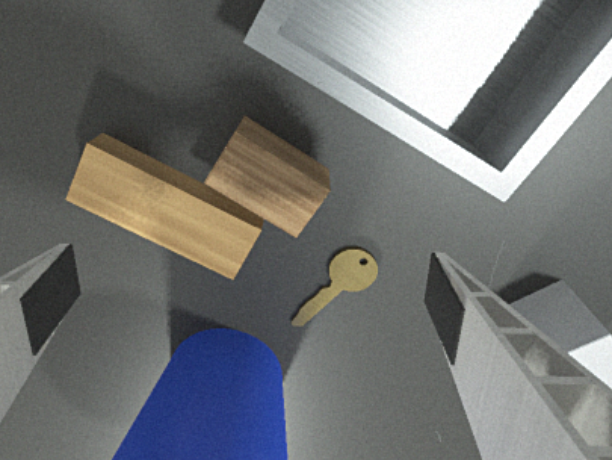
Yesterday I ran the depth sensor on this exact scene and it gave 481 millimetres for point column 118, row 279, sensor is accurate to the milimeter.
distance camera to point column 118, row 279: 481 millimetres
